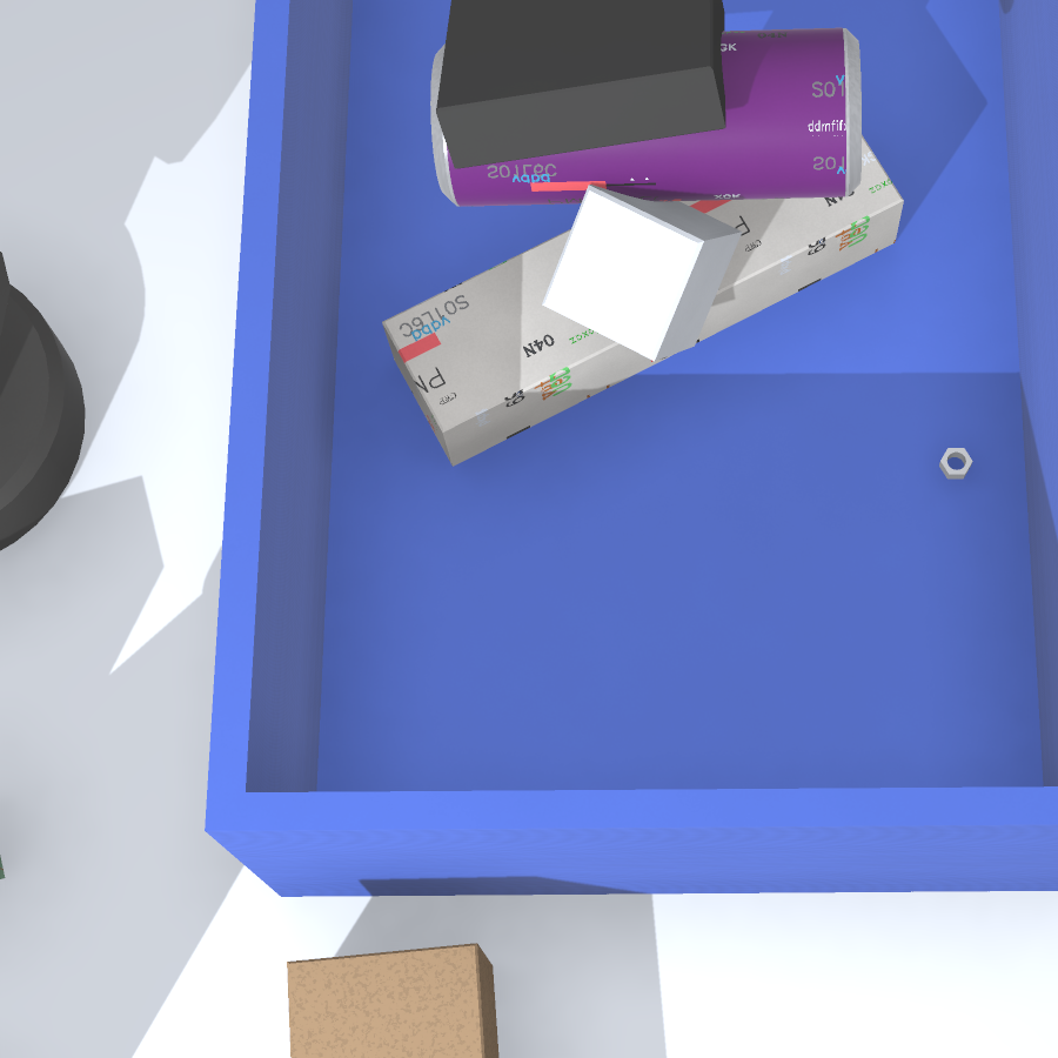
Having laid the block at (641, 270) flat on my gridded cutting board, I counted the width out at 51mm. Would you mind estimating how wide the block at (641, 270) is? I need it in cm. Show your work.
Real size = 5.1 cm (your figure)
There's nothing to calculate: the width is 5.1 cm.
